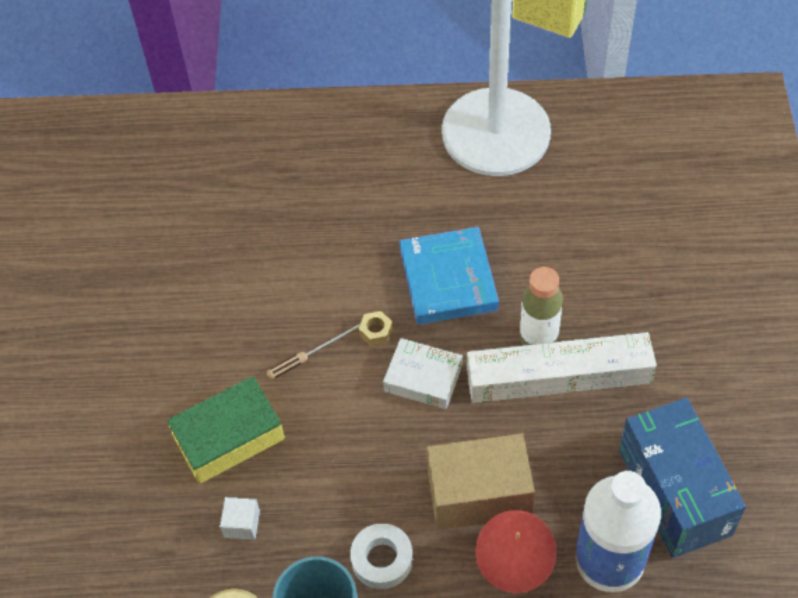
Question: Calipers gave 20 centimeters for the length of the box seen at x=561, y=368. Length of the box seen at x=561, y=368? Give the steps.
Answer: Physical size ≈ 20.0 cm (your figure)
Answer: 20.0 cm
